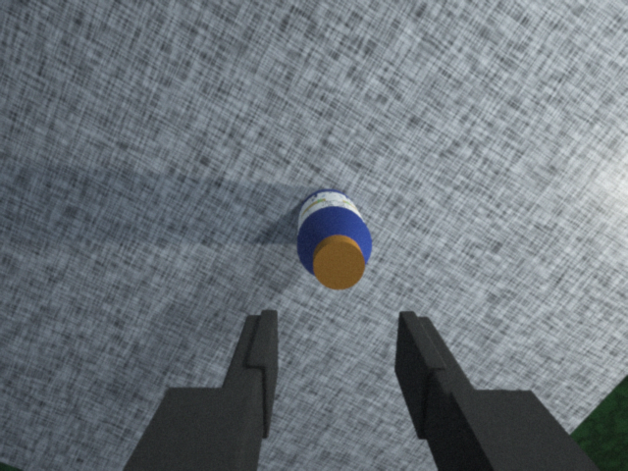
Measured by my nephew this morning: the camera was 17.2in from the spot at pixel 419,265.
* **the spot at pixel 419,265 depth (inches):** 17.2
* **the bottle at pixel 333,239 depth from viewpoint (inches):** 10.8
